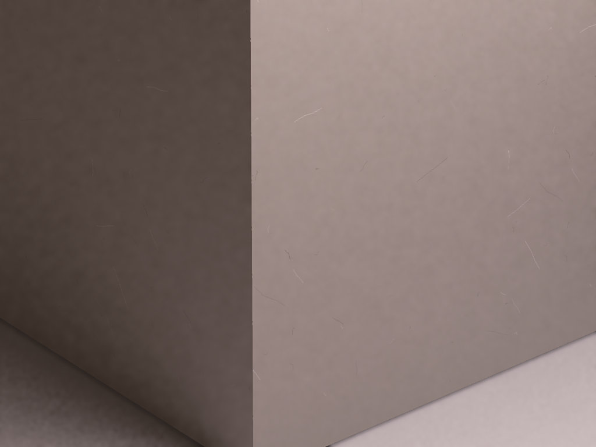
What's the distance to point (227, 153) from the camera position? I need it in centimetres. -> 75.4
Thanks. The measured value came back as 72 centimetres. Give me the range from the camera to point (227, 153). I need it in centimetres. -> 72
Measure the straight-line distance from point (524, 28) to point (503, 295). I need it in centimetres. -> 10.1
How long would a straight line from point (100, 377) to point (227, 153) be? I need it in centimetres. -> 13.5
